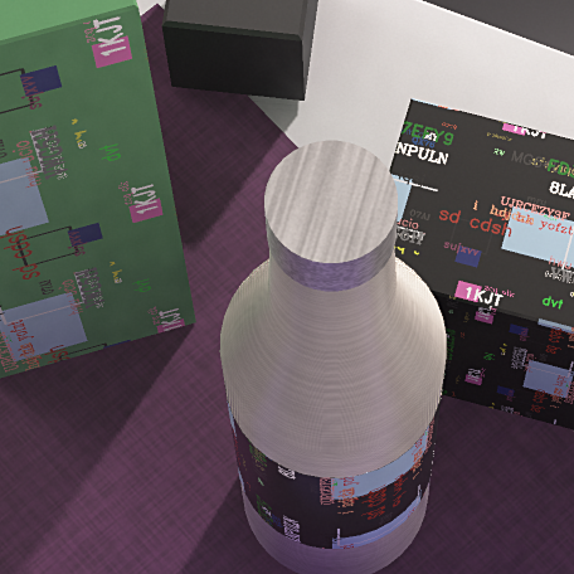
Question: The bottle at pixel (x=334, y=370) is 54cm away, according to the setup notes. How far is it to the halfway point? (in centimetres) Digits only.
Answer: 27

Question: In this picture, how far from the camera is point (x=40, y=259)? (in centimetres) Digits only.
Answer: 64.5

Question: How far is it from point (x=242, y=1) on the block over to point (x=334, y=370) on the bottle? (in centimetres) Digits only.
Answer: 21.4

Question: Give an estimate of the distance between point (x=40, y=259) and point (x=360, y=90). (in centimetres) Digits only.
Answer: 16.3

